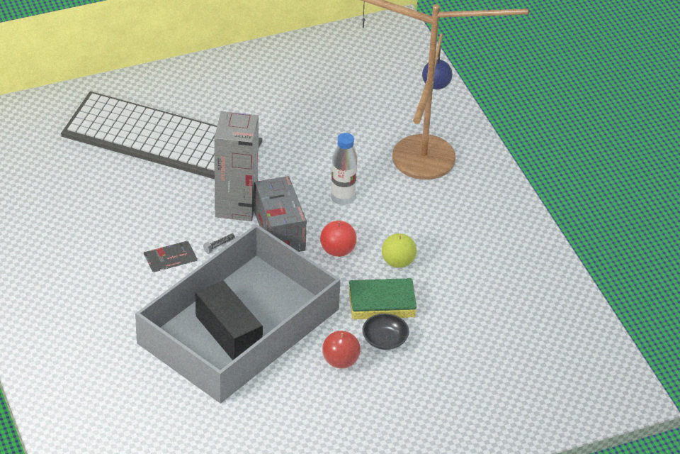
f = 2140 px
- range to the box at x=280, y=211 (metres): 3.83
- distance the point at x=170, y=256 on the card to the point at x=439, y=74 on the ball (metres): 0.61
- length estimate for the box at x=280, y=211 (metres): 0.14
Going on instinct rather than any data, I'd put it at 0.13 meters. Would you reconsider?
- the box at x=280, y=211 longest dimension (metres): 0.14
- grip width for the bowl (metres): 0.08
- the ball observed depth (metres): 3.99
